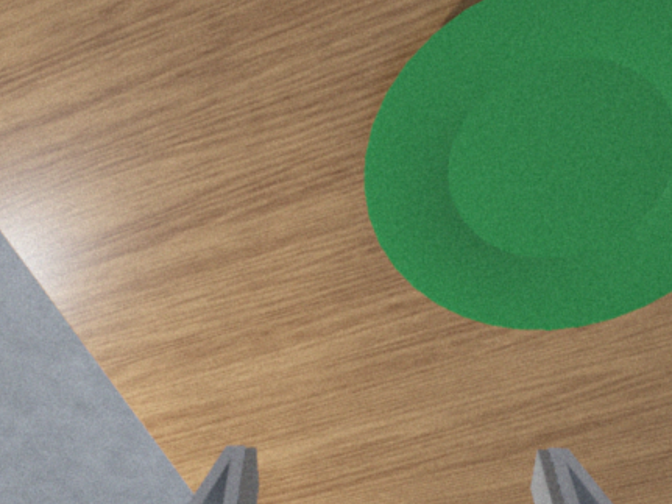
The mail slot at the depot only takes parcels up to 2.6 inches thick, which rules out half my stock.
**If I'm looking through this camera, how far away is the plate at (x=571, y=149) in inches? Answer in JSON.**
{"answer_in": 16}

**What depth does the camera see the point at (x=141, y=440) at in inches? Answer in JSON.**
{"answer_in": 73.5}

